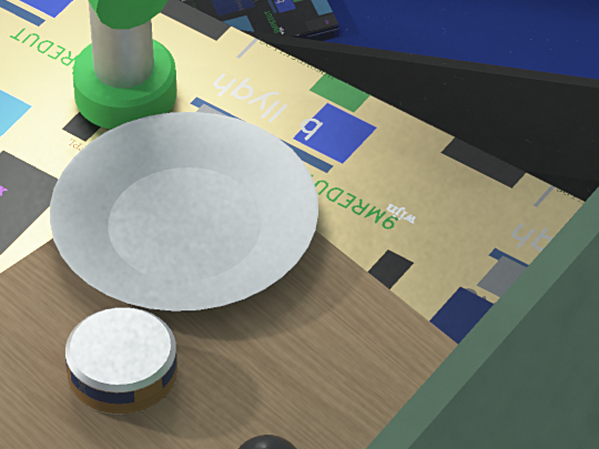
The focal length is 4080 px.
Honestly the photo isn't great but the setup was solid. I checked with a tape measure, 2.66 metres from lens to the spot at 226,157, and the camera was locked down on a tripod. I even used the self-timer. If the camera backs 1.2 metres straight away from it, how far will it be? 3.86 metres
